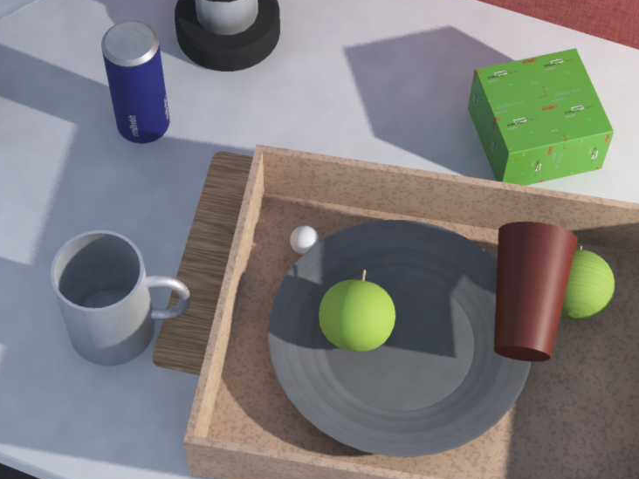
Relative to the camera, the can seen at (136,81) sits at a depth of 1.3 m.
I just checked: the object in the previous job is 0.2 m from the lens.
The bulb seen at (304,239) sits 1.3 m from the camera.
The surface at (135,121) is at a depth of 1.3 m.
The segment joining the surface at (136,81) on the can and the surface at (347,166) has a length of 0.2 m.
